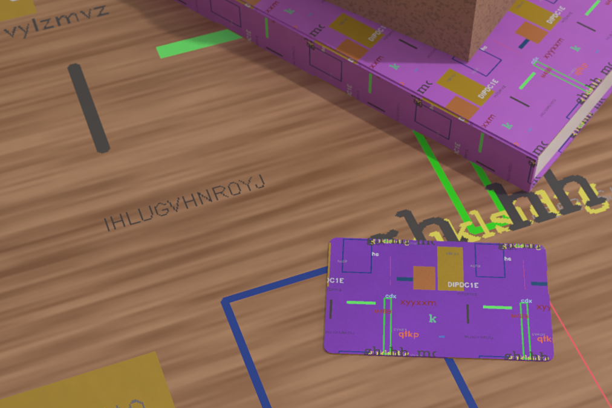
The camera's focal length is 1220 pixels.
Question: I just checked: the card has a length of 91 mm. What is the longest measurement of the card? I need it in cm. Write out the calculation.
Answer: Physical size = 9.1 cm (from the question)
There's nothing to calculate: the length is 9.1 cm.
